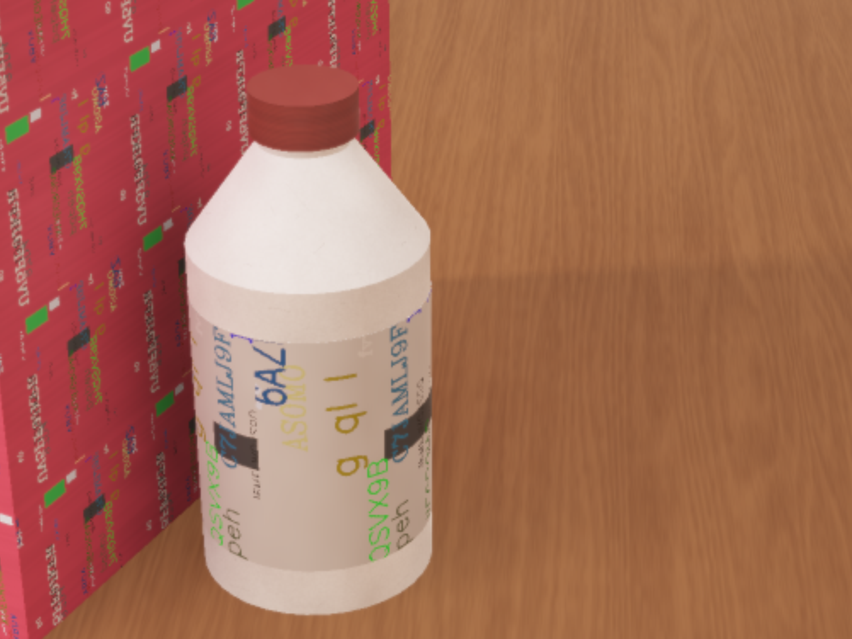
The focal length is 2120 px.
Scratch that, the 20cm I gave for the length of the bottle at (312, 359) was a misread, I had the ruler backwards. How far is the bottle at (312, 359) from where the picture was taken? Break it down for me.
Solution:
Actual span ~ 15.6 cm
Edges: (303, 65), (316, 613)
Span in pixels = sqrt((316 - 303)**2 + (613 - 65)**2) = 548 px
Depth = focal length * actual span / span in pixels = 2120 * 15.6 / 548 = 60.4 cm
